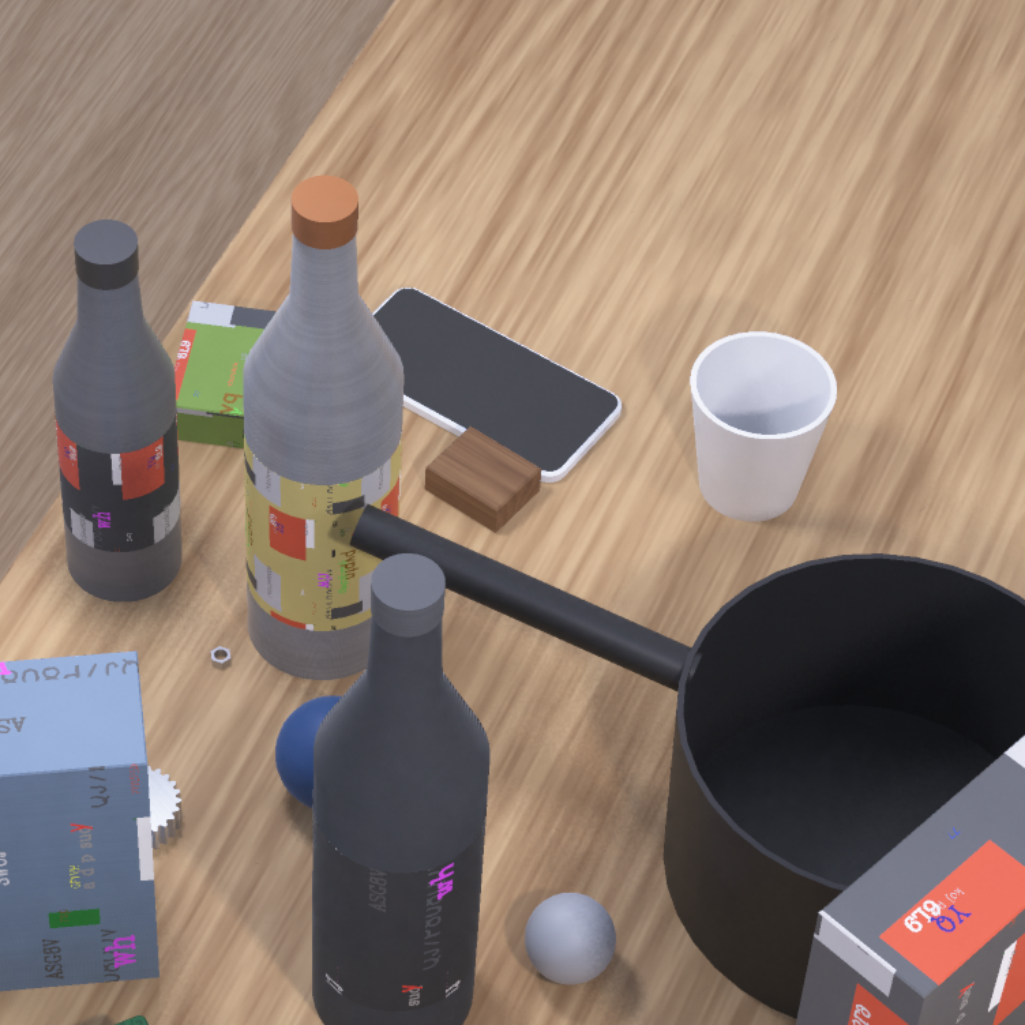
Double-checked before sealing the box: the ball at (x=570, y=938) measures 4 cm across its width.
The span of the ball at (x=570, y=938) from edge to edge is 4 cm.
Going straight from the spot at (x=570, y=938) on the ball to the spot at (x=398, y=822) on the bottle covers 17 cm.
